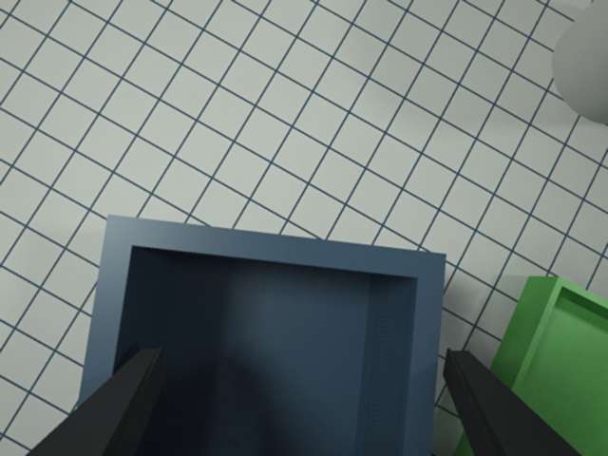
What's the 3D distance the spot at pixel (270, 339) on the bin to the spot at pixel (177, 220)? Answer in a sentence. Measured point to point, the spot at pixel (270, 339) on the bin and the spot at pixel (177, 220) are 2.2 inches apart.
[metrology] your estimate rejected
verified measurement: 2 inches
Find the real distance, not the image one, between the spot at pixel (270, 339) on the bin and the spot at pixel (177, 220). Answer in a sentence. The direct distance between the spot at pixel (270, 339) on the bin and the spot at pixel (177, 220) works out to 2 inches.
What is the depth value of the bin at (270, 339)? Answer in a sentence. Along the camera's viewing axis, the bin at (270, 339) is 5.7 inches out.
